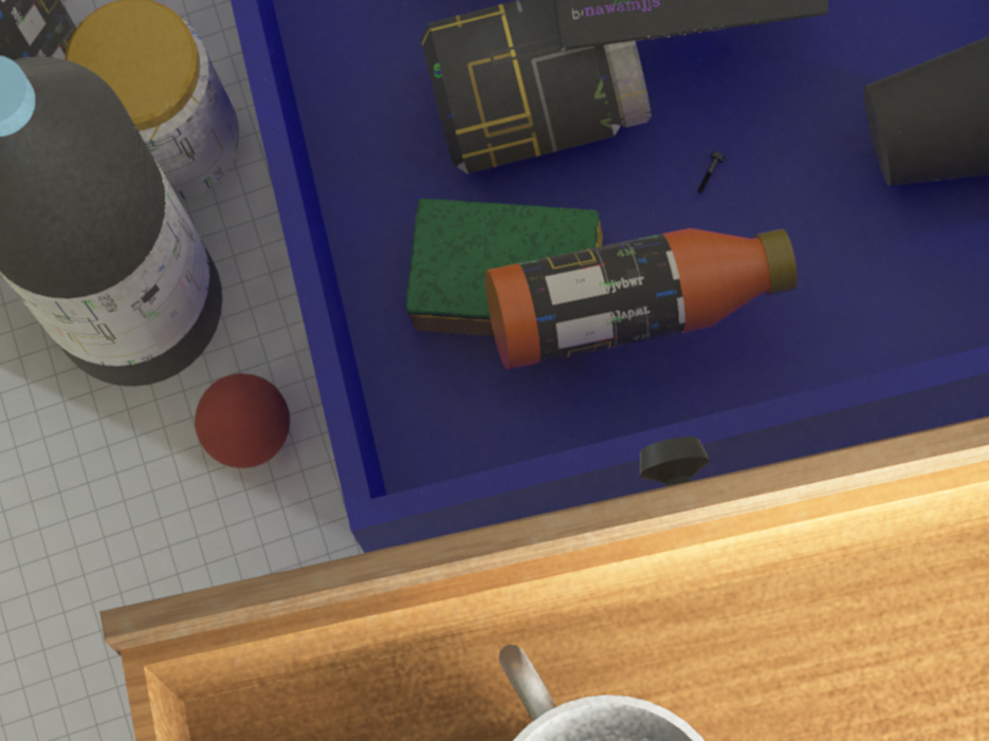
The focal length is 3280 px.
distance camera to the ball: 1.58 m
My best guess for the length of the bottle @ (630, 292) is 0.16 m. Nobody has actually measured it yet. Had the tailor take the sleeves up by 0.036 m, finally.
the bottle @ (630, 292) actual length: 0.15 m
